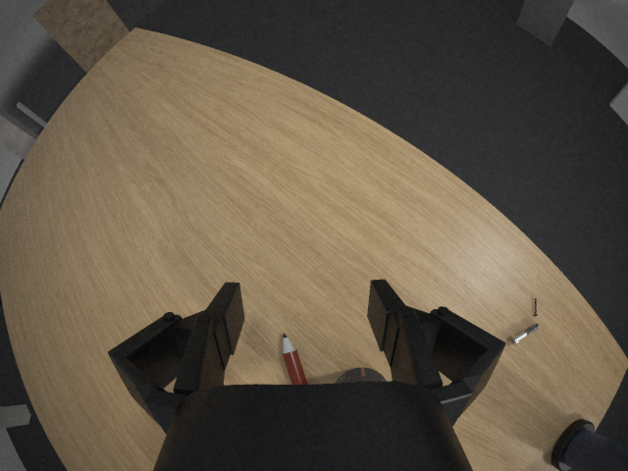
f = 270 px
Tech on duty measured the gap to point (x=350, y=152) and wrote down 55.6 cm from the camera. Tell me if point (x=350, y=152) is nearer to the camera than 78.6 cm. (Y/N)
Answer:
Y
